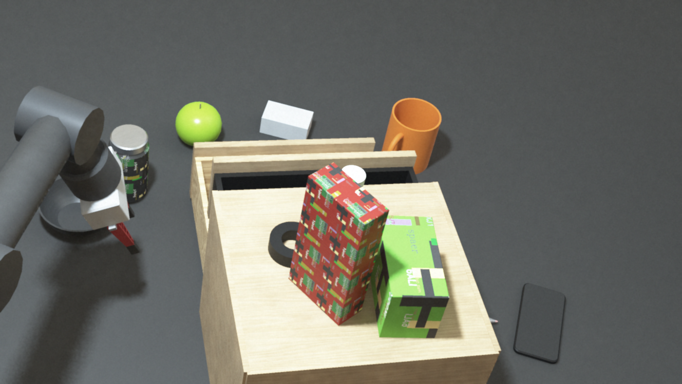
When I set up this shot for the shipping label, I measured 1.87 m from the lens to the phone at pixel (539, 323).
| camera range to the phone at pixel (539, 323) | 1.87 m. |
